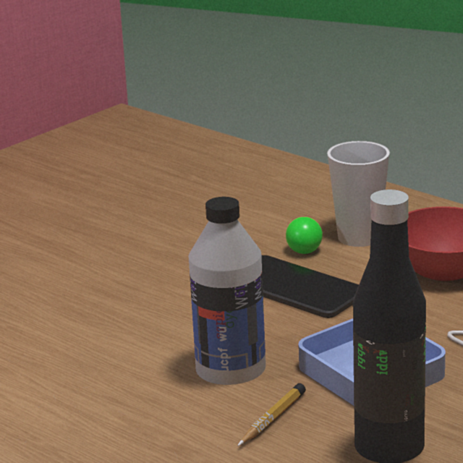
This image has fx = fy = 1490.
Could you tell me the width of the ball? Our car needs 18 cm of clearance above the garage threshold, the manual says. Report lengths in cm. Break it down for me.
Depth ≈ 159.7 cm
Edges: (286, 235), (322, 235)
Size in pixels = 322 − 286 = 36 px
True size = depth × size in pixels / focal length = 159.7 × 36 / 1490 = 3.9 cm
